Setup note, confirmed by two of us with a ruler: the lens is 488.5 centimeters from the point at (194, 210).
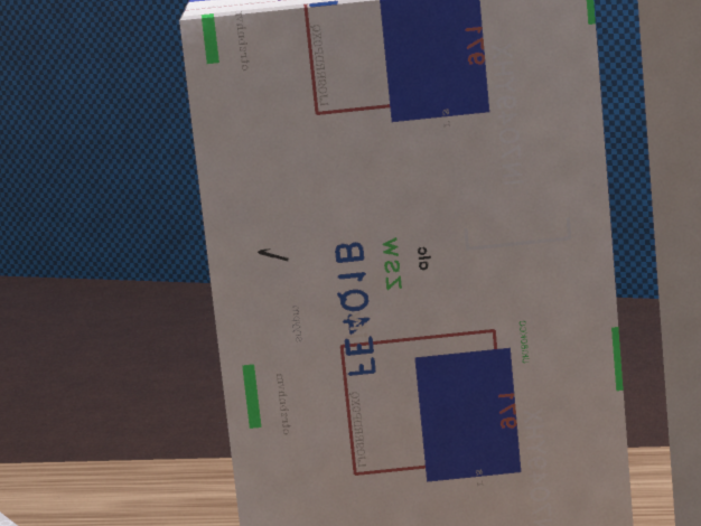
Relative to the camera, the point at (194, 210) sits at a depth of 488.5 centimeters.
